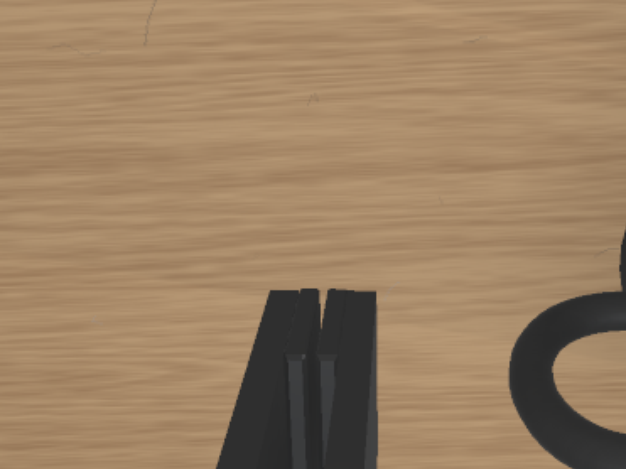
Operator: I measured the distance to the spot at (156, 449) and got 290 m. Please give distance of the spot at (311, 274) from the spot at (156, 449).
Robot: around 74mm
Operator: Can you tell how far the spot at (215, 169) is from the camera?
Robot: around 252mm
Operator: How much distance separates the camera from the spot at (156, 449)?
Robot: 290 m can't be right. It looks like about 287mm.
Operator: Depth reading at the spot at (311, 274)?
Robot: around 261mm
